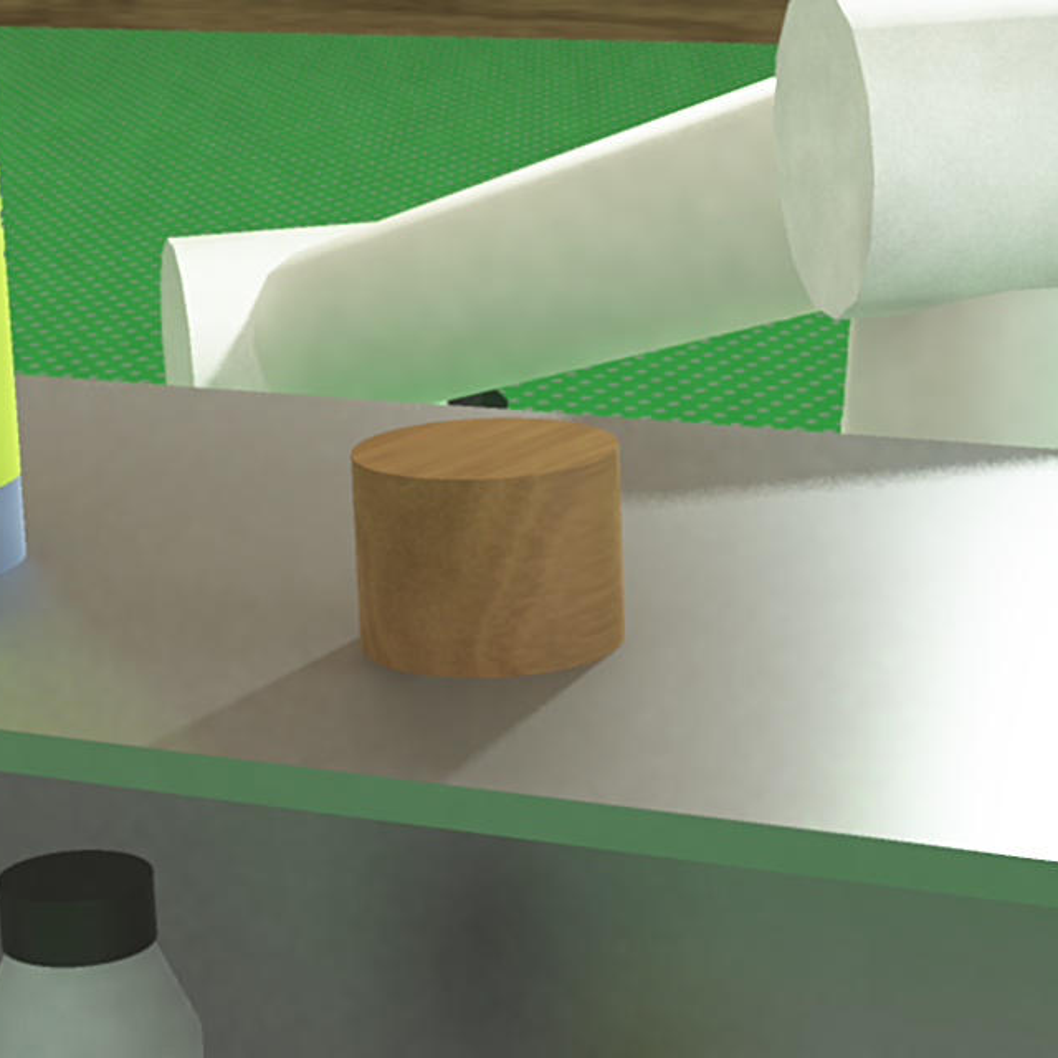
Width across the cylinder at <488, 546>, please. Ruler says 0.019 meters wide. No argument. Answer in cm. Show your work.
True size = 1.9 cm (as stated)
No estimate is needed, so the answer is 1.9 cm.
